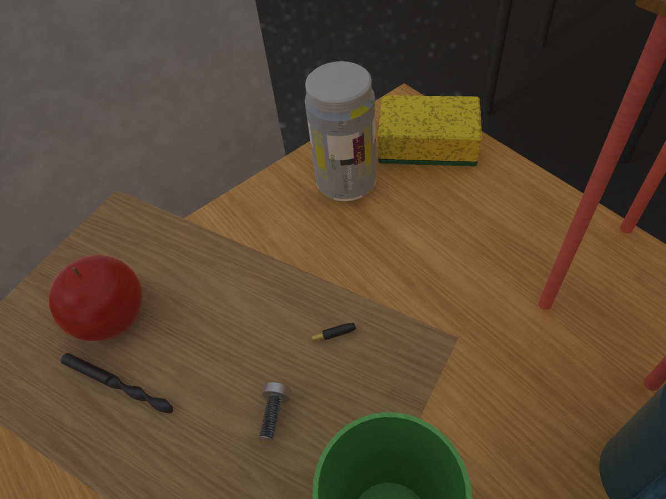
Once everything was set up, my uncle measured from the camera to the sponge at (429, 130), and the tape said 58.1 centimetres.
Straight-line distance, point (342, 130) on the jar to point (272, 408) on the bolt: 24.9 centimetres.
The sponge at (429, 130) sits 58.1 centimetres from the camera.
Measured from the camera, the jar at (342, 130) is 50.1 centimetres away.
